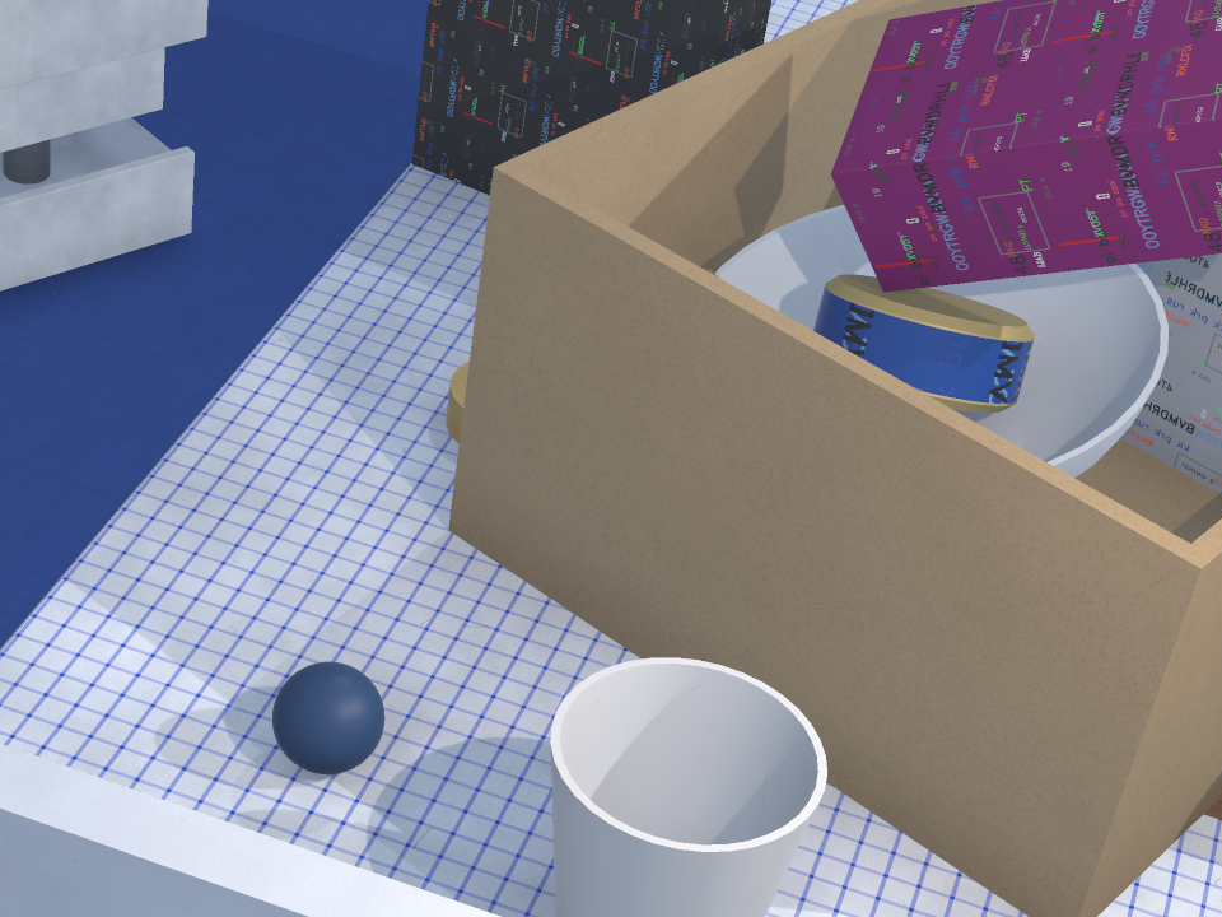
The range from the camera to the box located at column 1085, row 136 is 91.3 centimeters.
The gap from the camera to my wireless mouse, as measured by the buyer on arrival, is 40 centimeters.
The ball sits 88.6 centimeters from the camera.
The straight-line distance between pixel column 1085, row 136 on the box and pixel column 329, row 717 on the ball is 33.9 centimeters.
